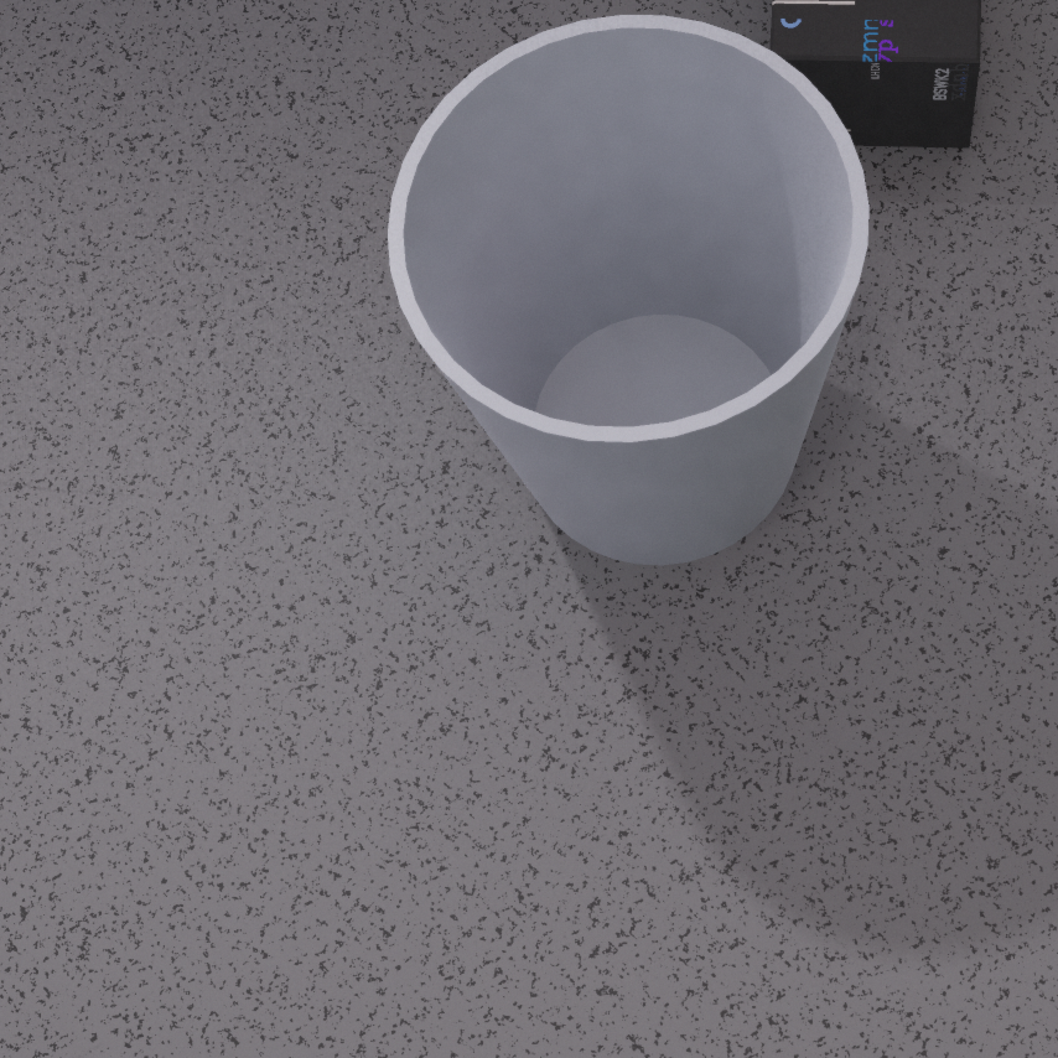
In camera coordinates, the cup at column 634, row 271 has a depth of 51.9 cm.
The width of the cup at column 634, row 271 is 9 cm.
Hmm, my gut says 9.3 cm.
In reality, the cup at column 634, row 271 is 9 cm wide.
